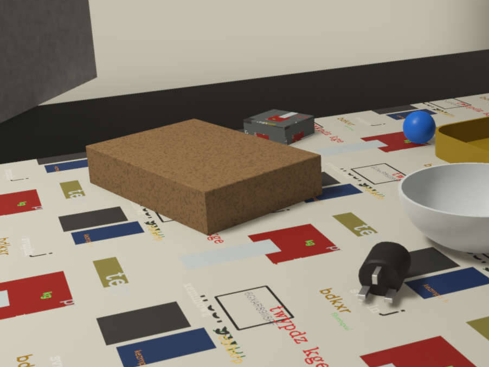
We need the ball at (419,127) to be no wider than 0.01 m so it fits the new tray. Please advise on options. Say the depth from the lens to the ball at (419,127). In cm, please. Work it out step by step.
Physical size ~ 4.2 cm
Edges: (403, 127), (435, 127)
Size in the image = 435 - 403 = 32 px
Focal length ~ 830 px
Distance from the camera = focal length * physical size / size in the image = 830 * 4.2 / 32 = 108.9 cm
